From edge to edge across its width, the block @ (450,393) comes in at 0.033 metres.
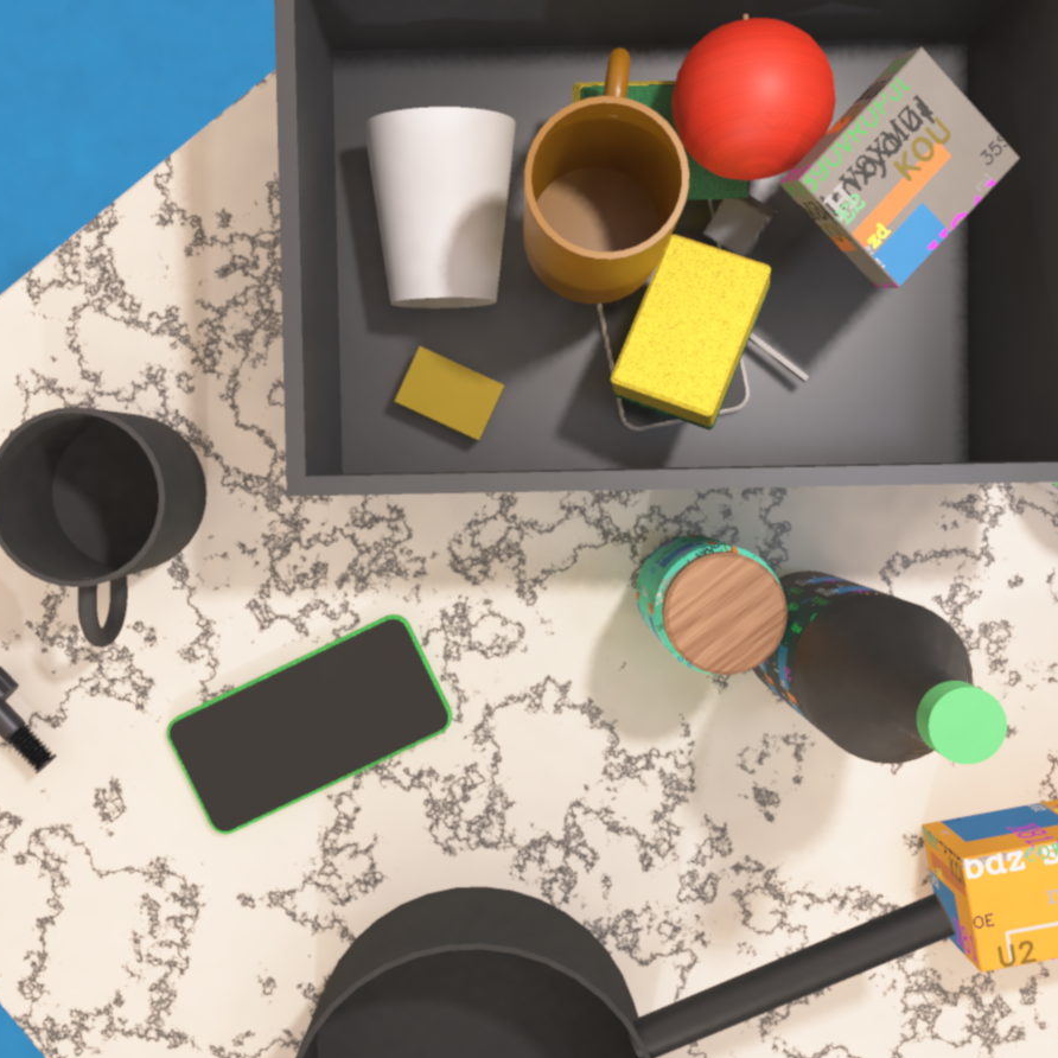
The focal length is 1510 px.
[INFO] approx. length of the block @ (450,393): 0.052 metres.
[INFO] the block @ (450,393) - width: 0.033 metres.
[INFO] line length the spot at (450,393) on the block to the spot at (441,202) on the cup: 0.11 metres.
